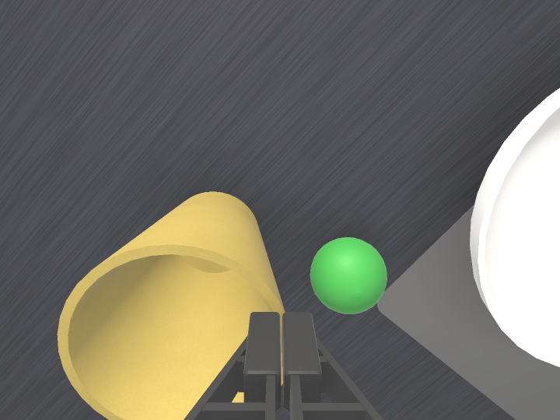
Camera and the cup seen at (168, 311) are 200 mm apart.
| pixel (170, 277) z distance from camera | 220 mm |
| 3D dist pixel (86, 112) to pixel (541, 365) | 370 mm |
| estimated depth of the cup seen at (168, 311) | 200 mm |
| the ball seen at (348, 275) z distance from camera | 208 mm |
